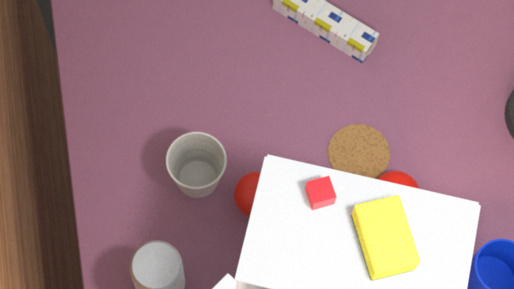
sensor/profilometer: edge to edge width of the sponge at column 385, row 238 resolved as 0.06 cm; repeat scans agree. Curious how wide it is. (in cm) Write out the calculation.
0.06 cm can't be right, so I'll go by the picture.
Distance ≈ 118.7 cm
Opposite edges: (360, 245), (410, 230)
Apparent size = √((410 − 360)² + (245 − 230)²) = 52 px
Focal length ≈ 1010 px
True size = distance × apparent size / focal length = 118.7 × 52 / 1010 = 6.1 cm
